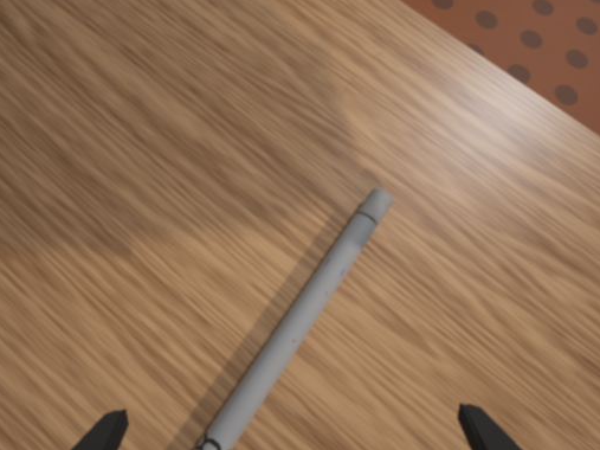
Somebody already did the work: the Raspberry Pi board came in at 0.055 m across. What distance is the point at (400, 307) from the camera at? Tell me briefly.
Estimated at 0.15 m.
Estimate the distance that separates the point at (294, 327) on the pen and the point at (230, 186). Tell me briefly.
approx 0.056 m
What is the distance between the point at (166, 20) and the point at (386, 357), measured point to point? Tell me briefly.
Around 0.156 m, point to point.
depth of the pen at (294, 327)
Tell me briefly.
The depth is 0.136 m.
